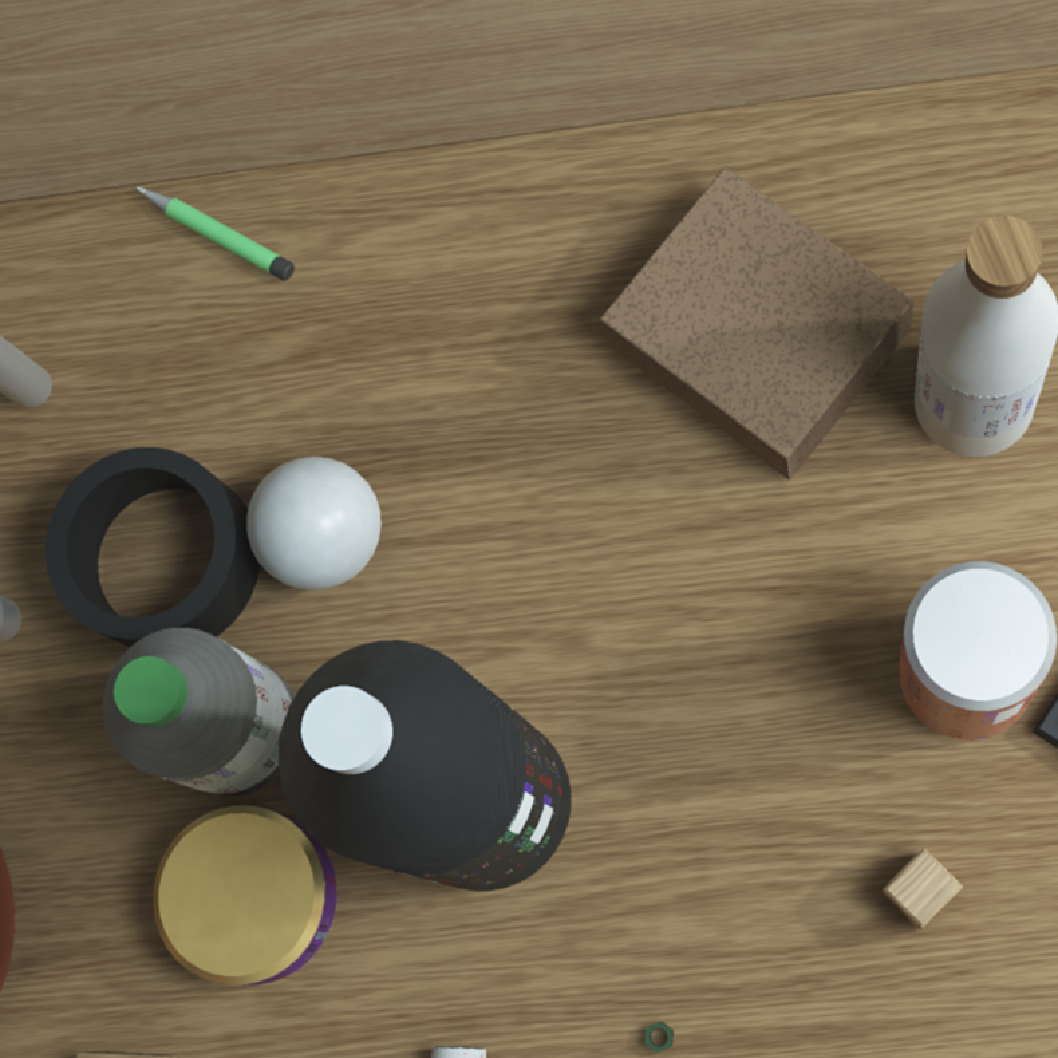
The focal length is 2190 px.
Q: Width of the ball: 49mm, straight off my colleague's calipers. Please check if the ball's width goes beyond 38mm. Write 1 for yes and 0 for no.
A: 1
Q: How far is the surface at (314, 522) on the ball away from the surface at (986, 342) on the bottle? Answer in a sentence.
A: Measured point to point, the surface at (314, 522) on the ball and the surface at (986, 342) on the bottle are 258mm apart.
